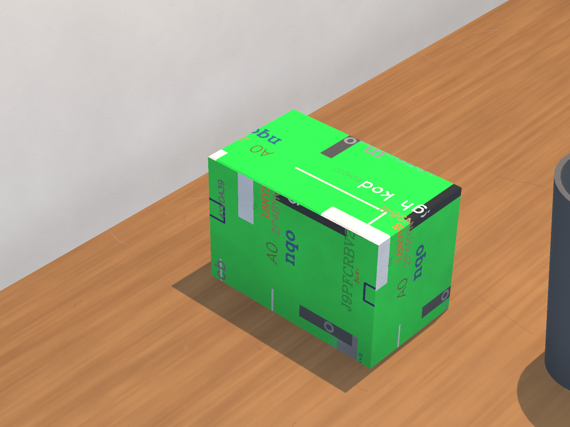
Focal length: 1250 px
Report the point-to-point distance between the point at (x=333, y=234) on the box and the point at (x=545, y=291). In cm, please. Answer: 14.9
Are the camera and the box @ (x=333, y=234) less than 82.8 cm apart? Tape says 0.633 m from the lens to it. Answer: Yes
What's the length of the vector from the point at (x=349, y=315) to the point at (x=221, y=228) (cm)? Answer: 9.3
